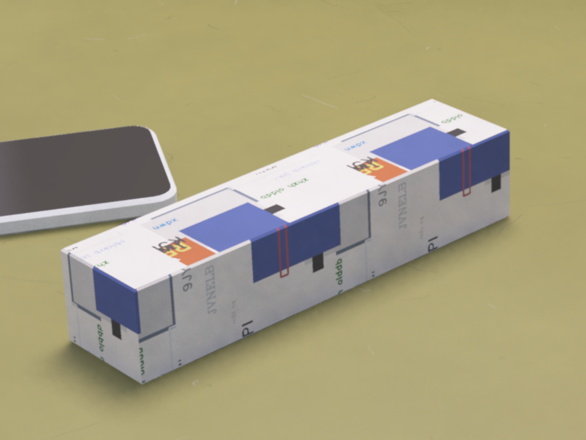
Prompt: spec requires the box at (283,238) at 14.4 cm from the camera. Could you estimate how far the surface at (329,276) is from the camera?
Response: 80.2 cm

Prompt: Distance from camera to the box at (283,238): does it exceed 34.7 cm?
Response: yes

